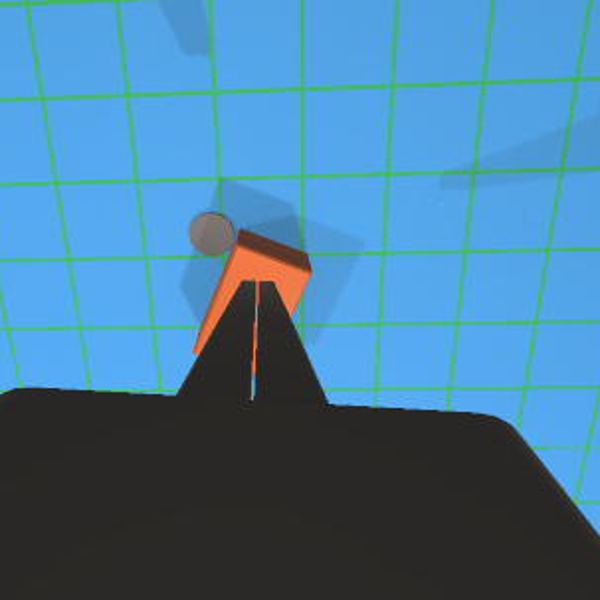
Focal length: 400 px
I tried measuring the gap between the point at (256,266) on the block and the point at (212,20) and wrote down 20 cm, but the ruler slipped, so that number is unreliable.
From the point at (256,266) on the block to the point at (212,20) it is 13 cm.
